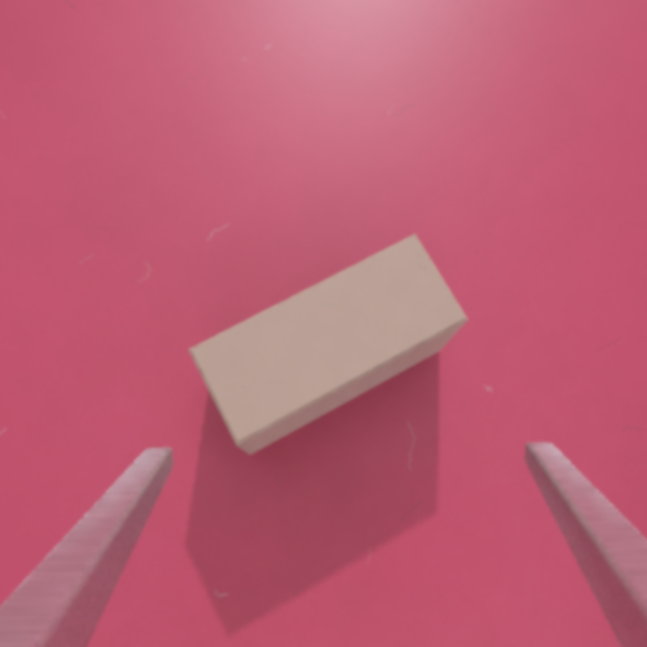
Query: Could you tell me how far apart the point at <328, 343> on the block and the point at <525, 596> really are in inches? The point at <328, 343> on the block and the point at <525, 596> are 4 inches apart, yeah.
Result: 4 inches.
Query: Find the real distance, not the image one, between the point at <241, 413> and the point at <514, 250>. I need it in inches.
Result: 5 inches.
